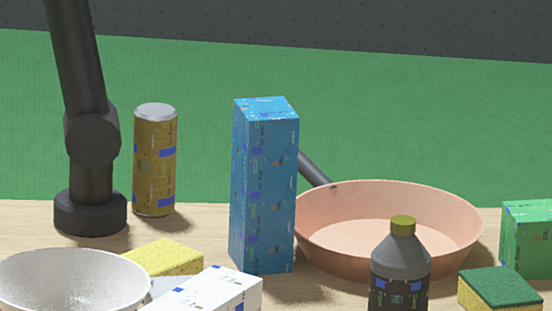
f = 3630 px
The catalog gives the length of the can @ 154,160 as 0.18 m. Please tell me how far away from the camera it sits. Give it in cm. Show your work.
Actual span = 18.0 cm (your figure)
Edge pixels: (152, 218), (156, 103)
Span in the image = √((156 − 152)² + (218 − 103)²) = 115 px
Distance from the camera = focal length × actual span ÷ span in the image = 3630 × 18.0 ÷ 115 = 568.2 cm
